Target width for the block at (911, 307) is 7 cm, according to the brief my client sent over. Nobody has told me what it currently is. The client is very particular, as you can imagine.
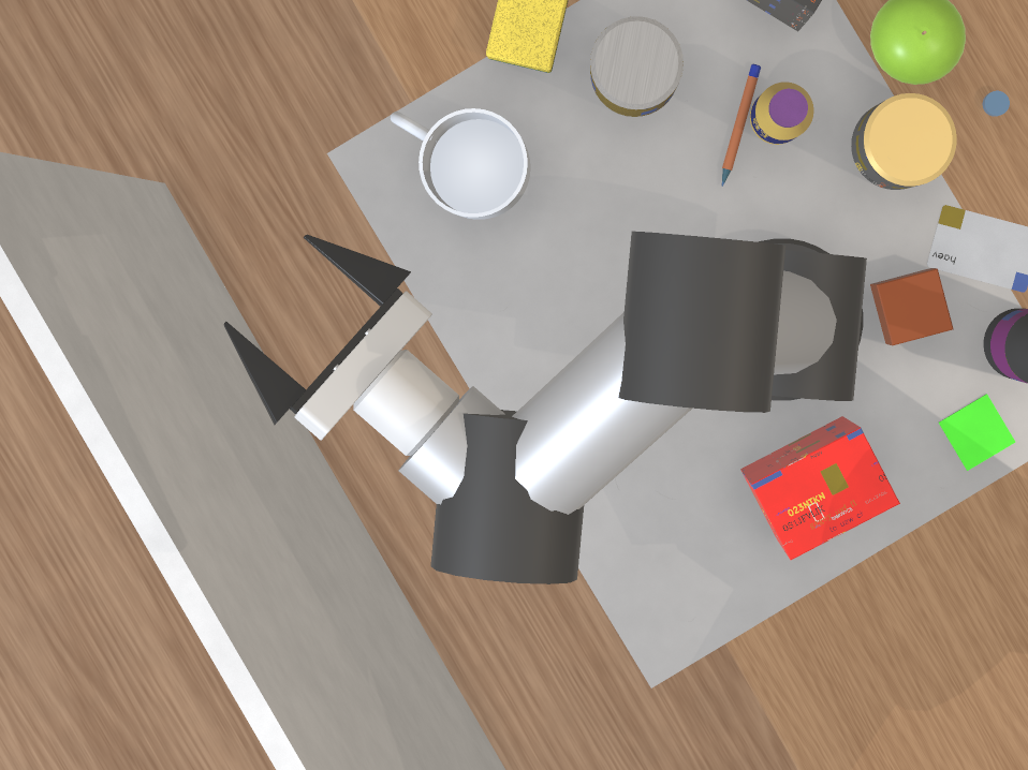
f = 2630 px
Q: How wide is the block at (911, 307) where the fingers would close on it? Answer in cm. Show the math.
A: Distance from the camera ≈ 214.6 cm
Endpoints: (878, 315), (944, 298)
Span in the image = √((944 - 878)² + (315 - 298)²) = 68 px
Actual span = distance from the camera × span in the image / focal length = 214.6 × 68 / 2630 = 5.5 cm
